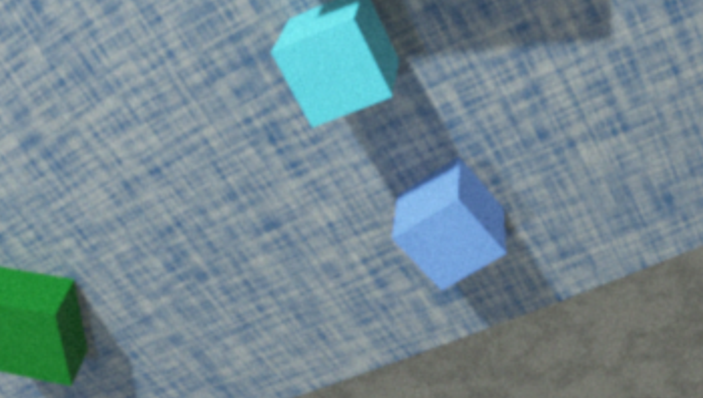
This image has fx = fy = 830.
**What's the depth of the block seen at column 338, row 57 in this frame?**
0.294 metres

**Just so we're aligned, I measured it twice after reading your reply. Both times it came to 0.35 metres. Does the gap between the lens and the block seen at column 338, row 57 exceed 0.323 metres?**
yes

